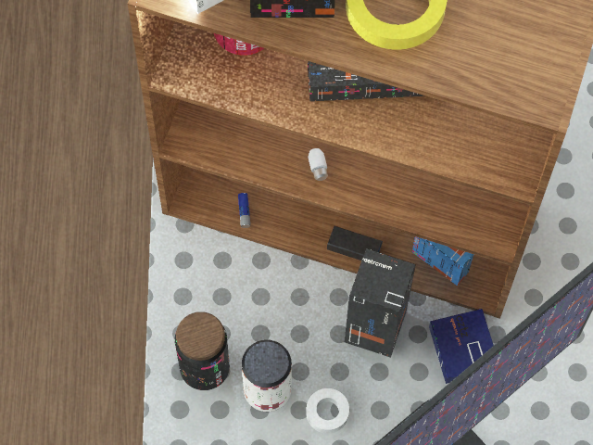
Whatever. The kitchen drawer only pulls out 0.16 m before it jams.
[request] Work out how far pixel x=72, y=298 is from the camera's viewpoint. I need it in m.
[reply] Looks like 3.4 m.
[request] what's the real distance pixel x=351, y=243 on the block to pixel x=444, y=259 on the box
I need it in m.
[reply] Approximately 0.14 m.
